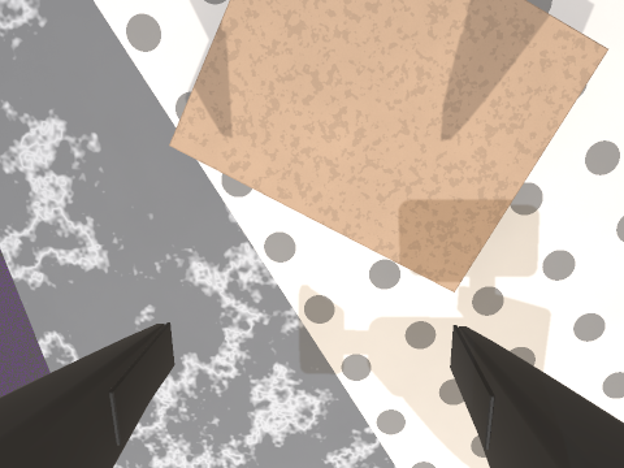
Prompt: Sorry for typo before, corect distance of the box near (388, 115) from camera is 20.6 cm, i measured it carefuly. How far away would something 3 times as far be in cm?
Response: 61.8 cm

